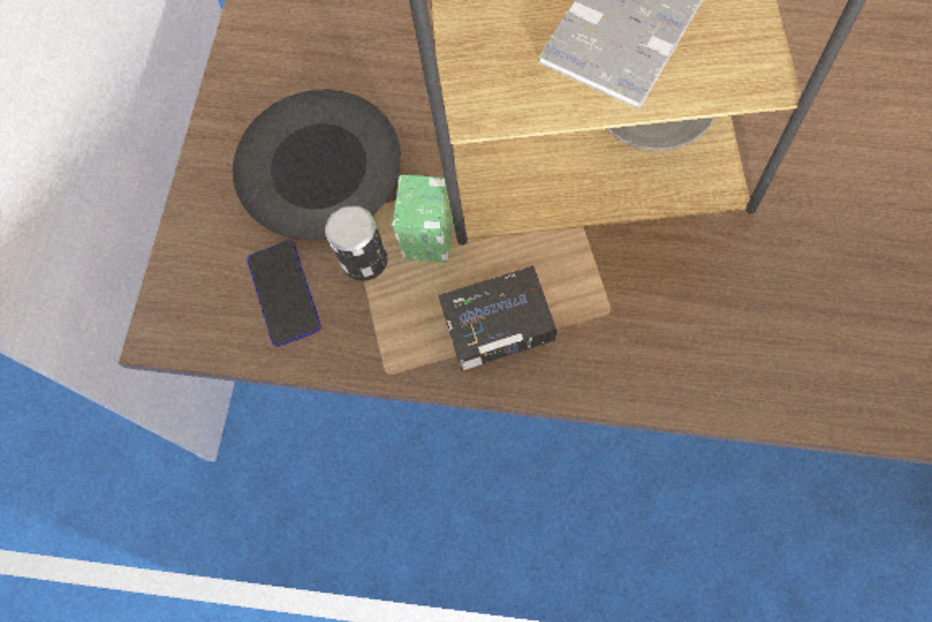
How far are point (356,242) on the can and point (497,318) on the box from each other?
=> Roughly 212 millimetres in a straight line.
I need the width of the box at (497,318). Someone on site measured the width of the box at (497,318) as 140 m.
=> 140 m can't be right. It looks like about 135 millimetres.
